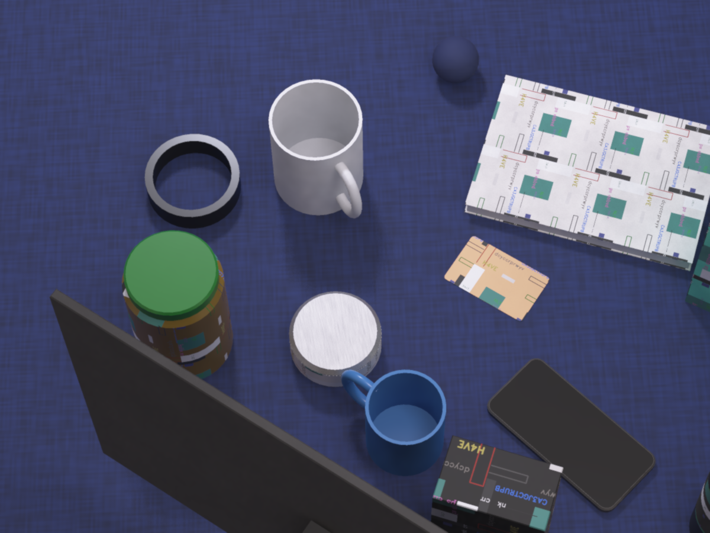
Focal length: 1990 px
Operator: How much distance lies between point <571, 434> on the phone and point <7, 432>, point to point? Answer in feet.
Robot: 1.7 ft
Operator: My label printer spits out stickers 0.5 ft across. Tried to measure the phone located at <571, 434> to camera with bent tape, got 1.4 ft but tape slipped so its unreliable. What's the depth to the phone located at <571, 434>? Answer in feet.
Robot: 5.9 ft
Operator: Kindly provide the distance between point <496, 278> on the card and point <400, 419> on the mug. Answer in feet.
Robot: 0.6 ft
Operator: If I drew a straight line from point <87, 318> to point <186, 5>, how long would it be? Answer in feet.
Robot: 2.2 ft
